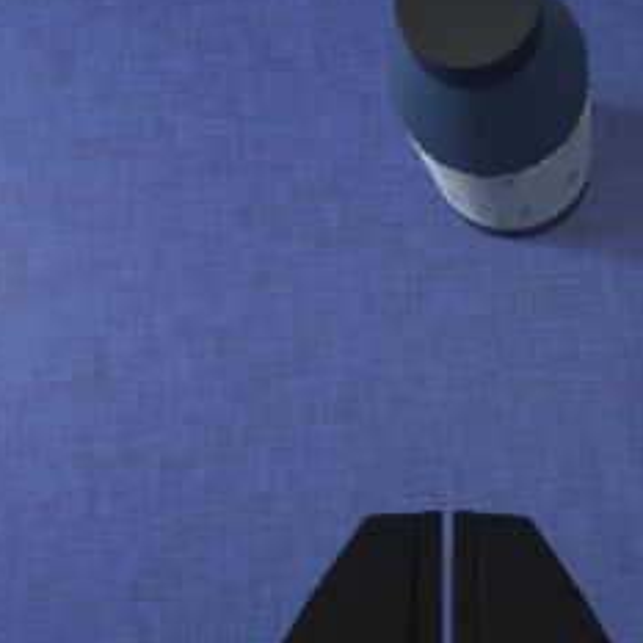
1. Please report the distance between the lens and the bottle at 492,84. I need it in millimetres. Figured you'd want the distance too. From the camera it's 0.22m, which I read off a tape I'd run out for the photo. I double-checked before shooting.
220 mm.
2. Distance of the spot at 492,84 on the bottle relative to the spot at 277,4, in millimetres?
167 mm.
